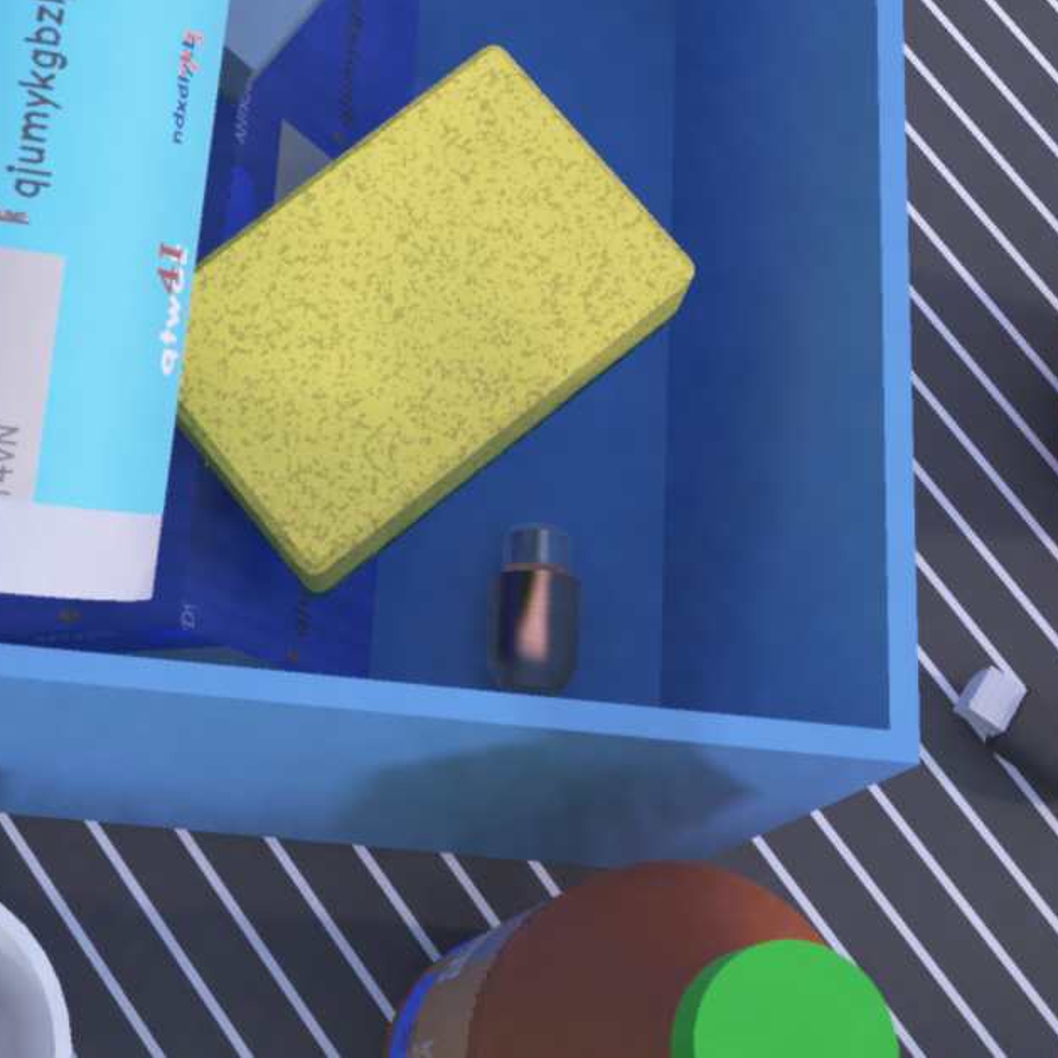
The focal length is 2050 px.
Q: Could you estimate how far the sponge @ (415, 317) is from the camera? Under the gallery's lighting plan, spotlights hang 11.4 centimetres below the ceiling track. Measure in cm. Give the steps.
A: Real size ≈ 6.9 cm
Opposite edges: (305, 183), (514, 446)
Size in pixels = sqrt((514 - 305)^2 + (446 - 183)^2) = 336 px
Depth = focal length * real size / size in pixels = 2050 * 6.9 / 336 = 42.1 cm
